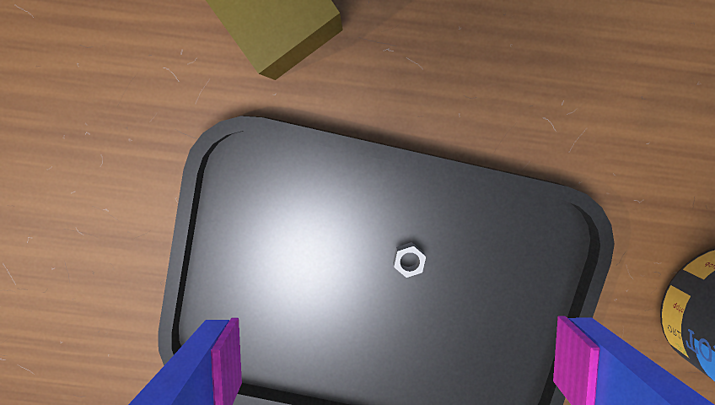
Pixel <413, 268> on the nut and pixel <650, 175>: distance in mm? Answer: 141
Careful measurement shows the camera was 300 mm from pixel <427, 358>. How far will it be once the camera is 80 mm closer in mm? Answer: 220
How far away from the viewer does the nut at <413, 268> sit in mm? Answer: 283
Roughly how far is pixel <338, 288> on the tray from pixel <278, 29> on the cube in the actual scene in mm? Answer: 153
